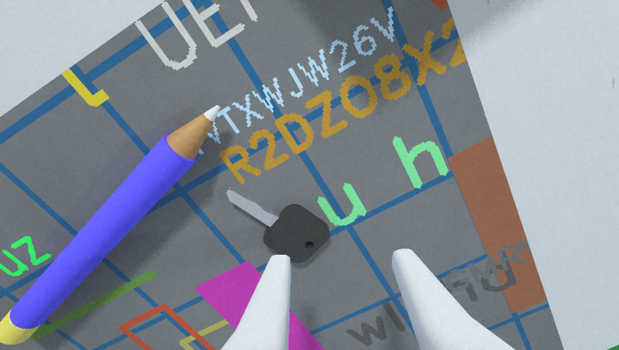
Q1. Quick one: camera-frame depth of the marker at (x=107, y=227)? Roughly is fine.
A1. It's 11cm away.

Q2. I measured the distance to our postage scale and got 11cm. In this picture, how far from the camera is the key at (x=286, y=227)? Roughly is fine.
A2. The depth is 13cm.

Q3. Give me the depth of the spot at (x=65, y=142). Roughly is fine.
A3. The spot at (x=65, y=142) sits about 11cm away.

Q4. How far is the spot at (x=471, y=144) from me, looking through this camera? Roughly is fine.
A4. 12cm.

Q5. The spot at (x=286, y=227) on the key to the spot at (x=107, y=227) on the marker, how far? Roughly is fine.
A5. My estimate is 7cm.

